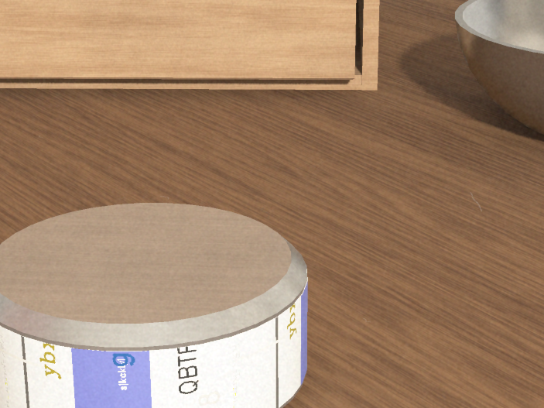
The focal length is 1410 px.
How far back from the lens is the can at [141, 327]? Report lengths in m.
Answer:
Depth: 0.321 m.
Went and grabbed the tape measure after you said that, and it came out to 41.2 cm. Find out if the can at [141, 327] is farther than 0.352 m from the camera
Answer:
Yes
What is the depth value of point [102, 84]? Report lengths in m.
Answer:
0.796 m.
